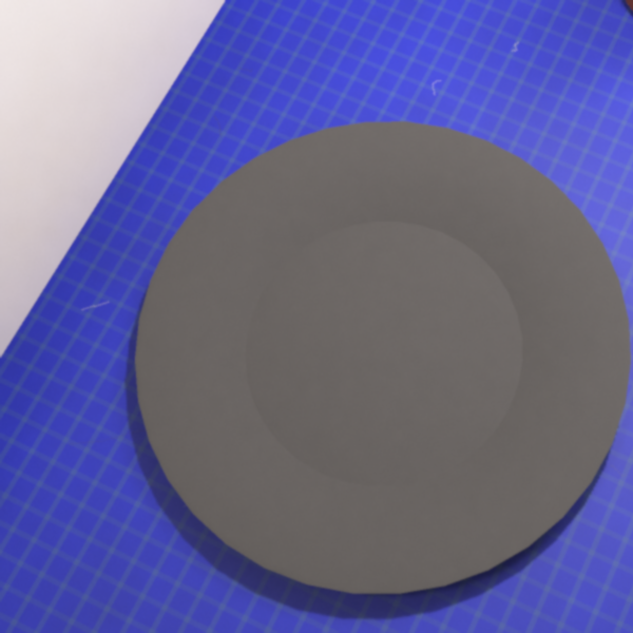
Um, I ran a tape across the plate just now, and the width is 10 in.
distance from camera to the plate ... 22.7 in
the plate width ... 10 in
